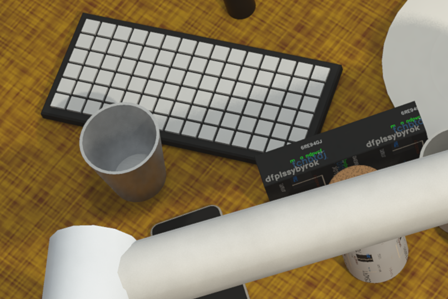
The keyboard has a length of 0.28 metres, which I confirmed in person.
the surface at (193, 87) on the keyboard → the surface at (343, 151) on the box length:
0.21 metres
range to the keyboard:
2.07 metres
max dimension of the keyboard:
0.28 metres
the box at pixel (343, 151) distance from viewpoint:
1.94 metres
